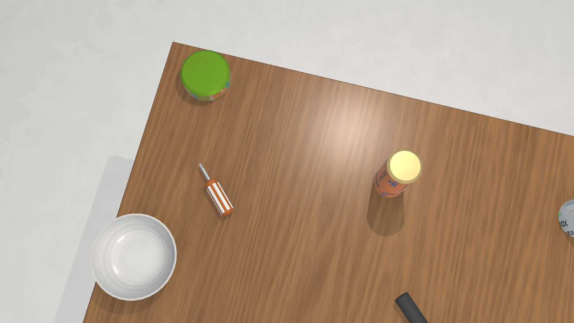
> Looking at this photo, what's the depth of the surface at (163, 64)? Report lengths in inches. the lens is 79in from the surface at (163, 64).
79in
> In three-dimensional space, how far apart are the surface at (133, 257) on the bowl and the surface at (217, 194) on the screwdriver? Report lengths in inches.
8.1in
